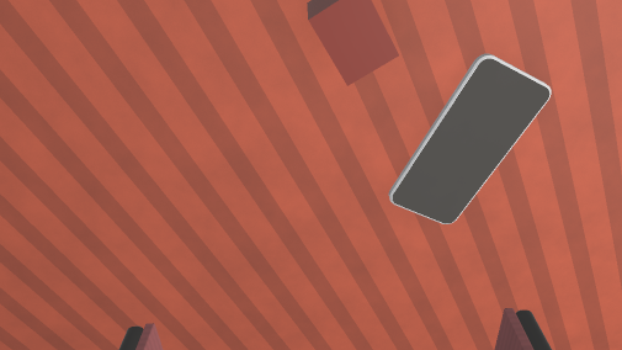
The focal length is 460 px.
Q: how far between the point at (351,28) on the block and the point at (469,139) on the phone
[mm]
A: 164 mm
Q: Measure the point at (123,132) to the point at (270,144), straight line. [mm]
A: 126 mm
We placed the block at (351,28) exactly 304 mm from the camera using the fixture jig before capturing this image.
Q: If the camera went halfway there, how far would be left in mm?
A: 152 mm
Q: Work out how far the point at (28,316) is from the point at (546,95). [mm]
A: 568 mm
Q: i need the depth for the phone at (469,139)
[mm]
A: 403 mm
